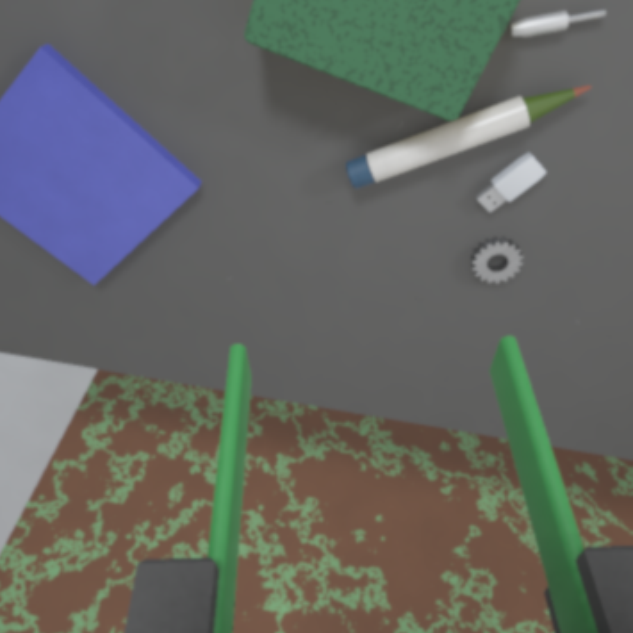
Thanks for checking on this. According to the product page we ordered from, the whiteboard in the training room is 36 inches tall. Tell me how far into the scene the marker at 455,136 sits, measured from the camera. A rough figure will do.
The camera is 11 inches from the marker at 455,136.

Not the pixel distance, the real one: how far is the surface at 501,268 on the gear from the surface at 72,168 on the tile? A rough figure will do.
Close to 10 inches.

